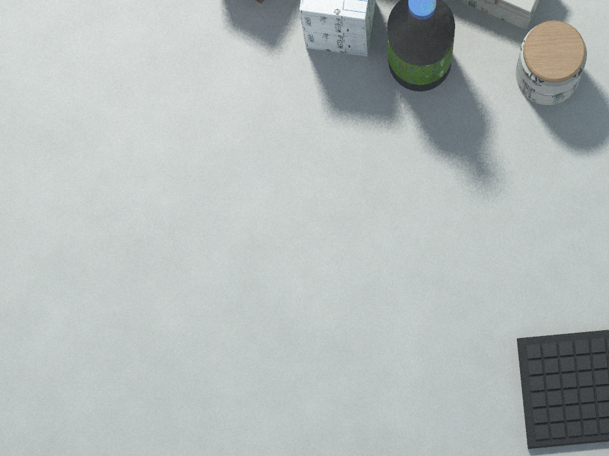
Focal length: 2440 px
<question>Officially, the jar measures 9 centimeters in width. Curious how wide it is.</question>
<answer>9 centimeters.</answer>
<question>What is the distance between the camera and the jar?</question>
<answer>Around 339 centimeters.</answer>
